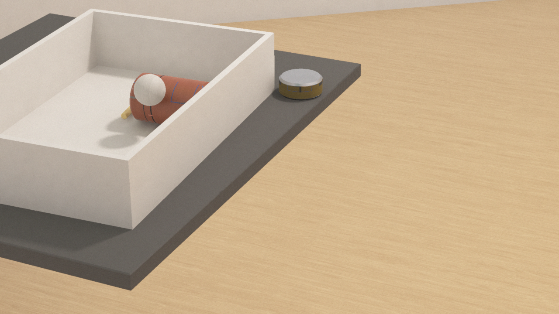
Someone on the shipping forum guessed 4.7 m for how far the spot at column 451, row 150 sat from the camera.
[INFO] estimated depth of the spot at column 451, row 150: 4.1 m
